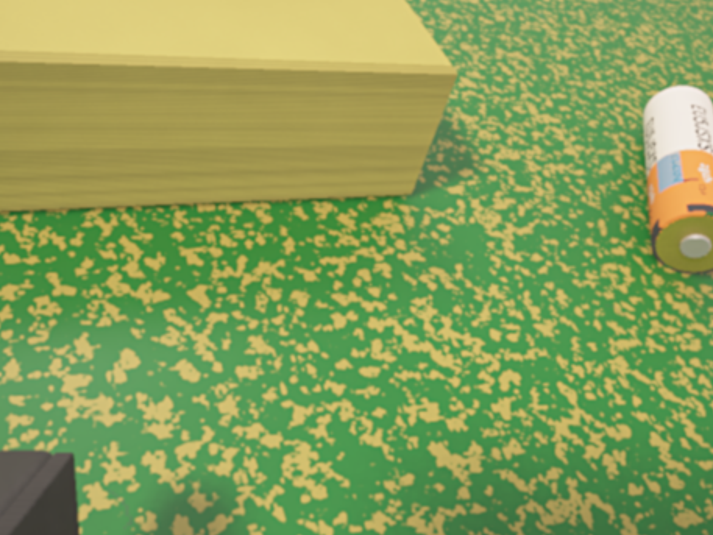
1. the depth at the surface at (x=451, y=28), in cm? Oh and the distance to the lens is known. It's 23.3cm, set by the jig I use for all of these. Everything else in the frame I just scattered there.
23.3cm.
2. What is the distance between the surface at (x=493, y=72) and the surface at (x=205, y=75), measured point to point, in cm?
12.2cm.
